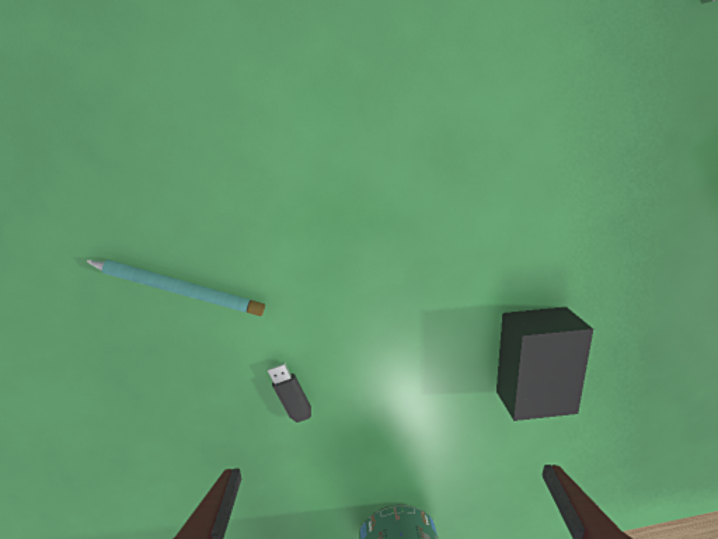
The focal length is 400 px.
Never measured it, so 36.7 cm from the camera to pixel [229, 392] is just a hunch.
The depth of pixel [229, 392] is 28 cm.
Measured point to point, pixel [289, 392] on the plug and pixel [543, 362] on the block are 16.8 cm apart.
